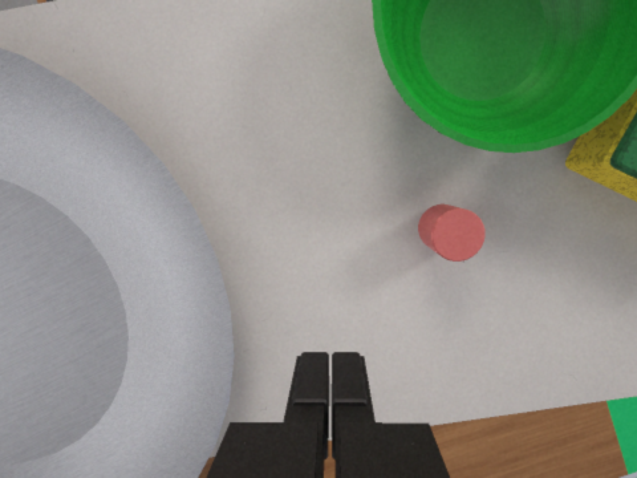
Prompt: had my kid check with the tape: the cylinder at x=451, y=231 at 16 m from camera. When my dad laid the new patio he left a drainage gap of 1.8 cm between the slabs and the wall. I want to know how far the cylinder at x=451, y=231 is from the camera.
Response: I think there's been a mix-up: it looks like 15.7 cm, not 16 m.

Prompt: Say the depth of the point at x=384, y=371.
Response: 19.6 cm

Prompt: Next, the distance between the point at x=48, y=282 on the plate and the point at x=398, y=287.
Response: 17.1 cm

